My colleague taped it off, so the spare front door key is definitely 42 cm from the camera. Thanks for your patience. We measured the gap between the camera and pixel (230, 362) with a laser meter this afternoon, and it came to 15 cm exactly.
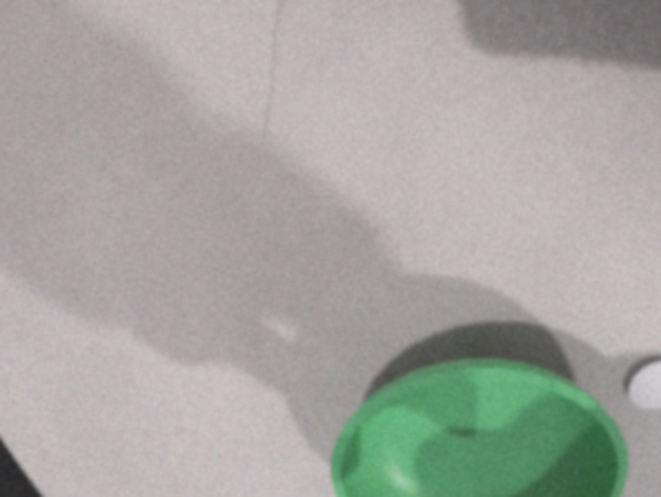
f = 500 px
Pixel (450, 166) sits 11 cm from the camera.
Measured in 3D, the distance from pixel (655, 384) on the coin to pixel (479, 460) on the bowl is 6 cm.
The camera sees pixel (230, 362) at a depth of 15 cm.
